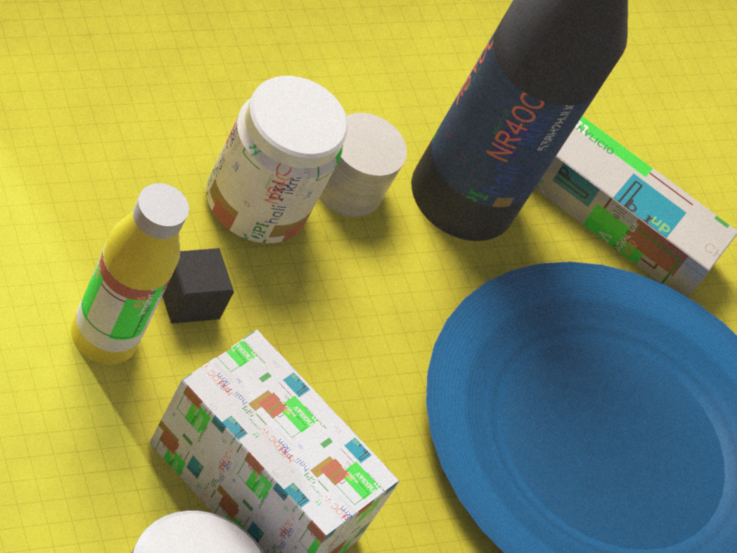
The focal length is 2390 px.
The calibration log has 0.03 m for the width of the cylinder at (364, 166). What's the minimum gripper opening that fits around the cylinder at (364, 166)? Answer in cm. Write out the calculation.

Actual size ≈ 3.0 cm (given)
There's nothing to calculate: the width is 3.0 cm.
